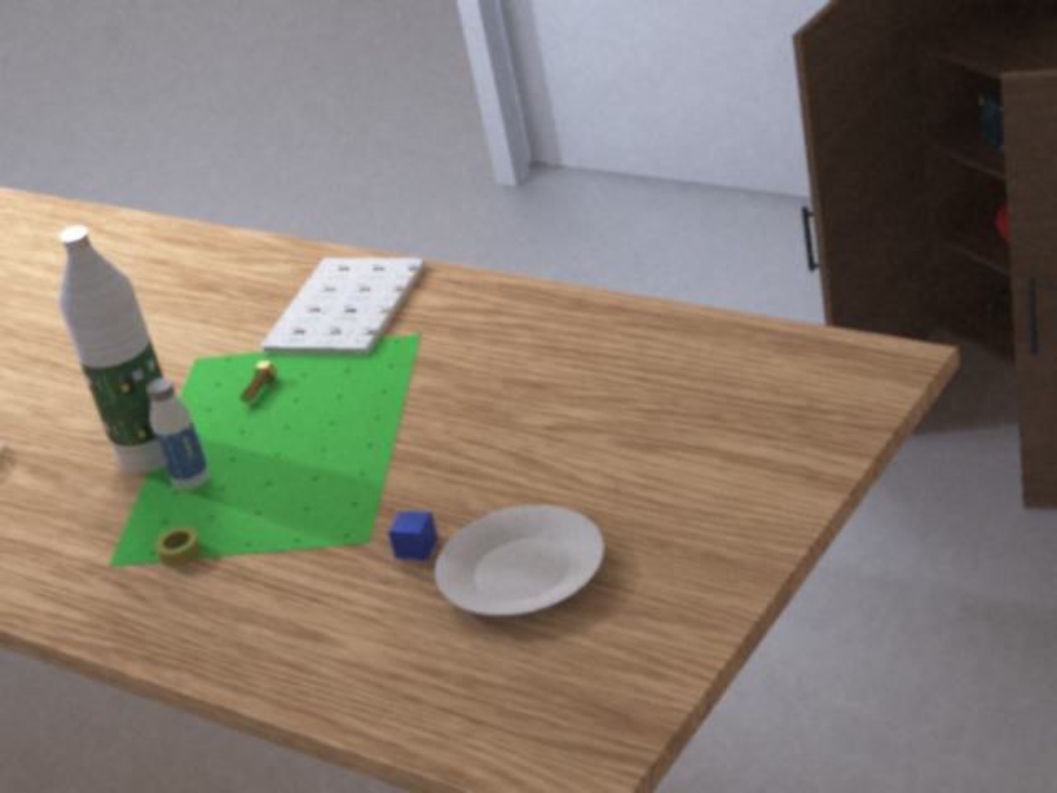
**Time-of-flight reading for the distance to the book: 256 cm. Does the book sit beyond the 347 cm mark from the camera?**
no

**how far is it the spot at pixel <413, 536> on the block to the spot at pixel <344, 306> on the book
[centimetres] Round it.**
57 cm

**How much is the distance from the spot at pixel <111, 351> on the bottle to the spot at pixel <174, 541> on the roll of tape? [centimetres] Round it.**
24 cm

